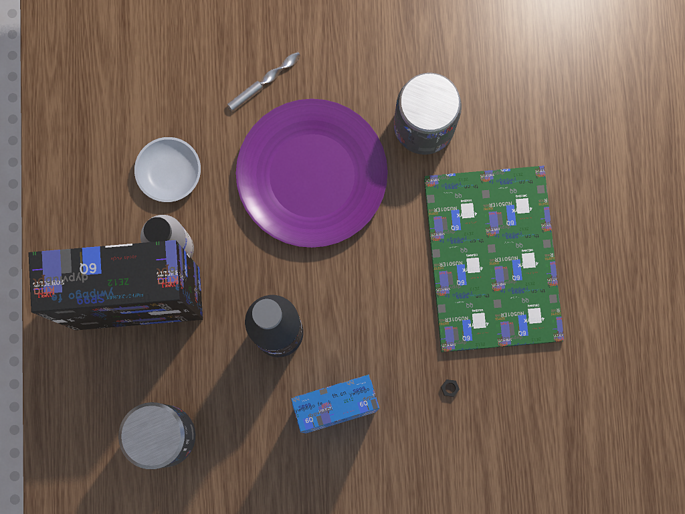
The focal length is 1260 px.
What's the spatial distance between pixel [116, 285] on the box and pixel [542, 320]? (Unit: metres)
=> 0.52
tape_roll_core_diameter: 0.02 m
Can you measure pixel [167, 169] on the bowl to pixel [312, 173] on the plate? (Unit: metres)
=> 0.18
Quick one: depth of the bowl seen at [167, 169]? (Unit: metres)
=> 1.55
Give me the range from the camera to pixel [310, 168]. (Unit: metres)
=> 1.55
